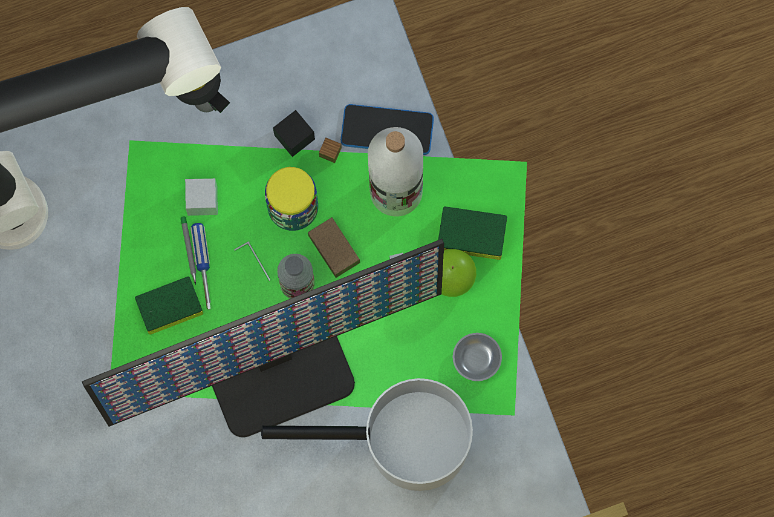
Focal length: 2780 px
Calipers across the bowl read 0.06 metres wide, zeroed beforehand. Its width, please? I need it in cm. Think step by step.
Physical size ≈ 6.0 cm (as stated)
So the width is 6.0 cm.
